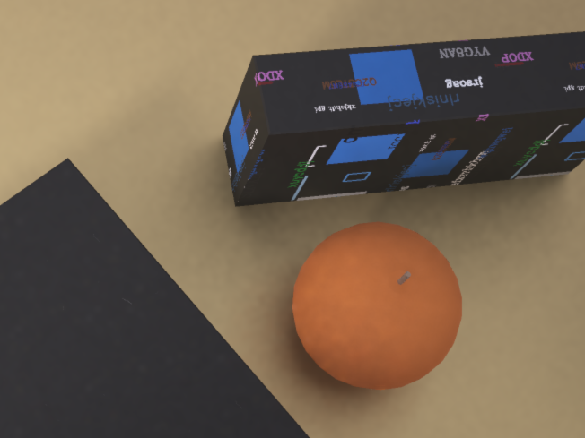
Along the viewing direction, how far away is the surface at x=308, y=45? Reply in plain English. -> Estimated at 58.8 cm.
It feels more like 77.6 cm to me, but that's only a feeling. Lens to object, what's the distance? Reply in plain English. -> Depth: 58.8 cm.
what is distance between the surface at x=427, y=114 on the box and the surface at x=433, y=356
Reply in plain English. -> About 10.6 cm apart.
